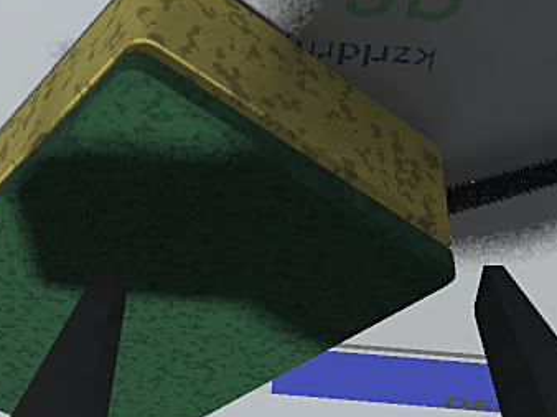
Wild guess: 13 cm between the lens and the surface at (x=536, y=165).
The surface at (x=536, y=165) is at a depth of 15.7 cm.
